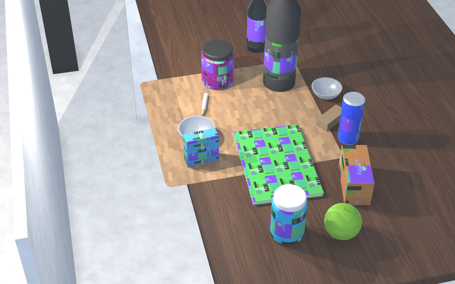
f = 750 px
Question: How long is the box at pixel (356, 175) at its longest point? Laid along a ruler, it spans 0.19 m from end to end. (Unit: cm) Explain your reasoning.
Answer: Real span = 19.0 cm (your figure)
So the length is 19.0 cm.
